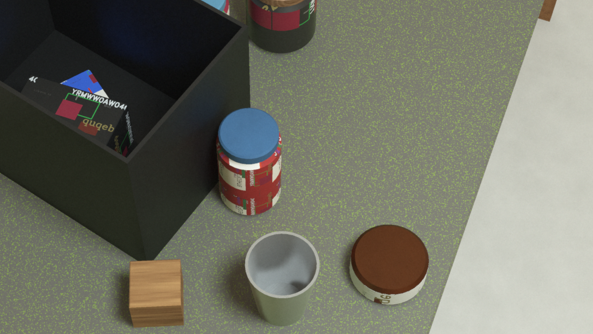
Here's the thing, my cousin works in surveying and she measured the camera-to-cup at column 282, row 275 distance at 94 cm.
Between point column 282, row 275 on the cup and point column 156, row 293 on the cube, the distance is 10 cm.
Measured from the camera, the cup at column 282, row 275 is 94 cm away.
